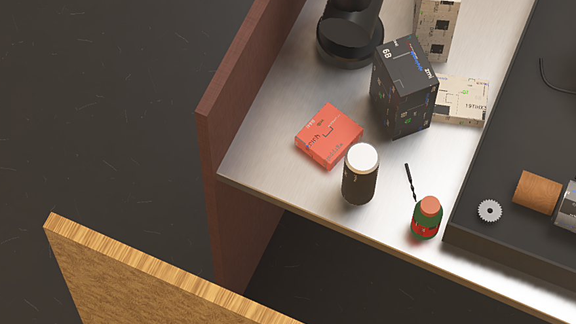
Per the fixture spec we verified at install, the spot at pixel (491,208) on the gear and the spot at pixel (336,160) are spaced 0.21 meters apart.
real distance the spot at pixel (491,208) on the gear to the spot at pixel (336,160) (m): 0.21
